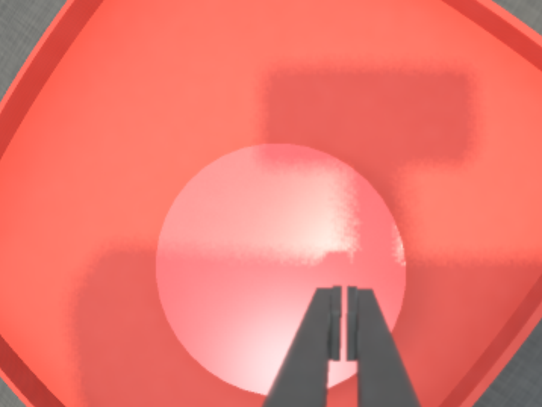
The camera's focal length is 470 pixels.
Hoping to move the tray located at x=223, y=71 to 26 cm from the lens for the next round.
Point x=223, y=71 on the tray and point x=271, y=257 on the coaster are 7 cm apart.
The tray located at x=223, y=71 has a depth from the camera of 16 cm.
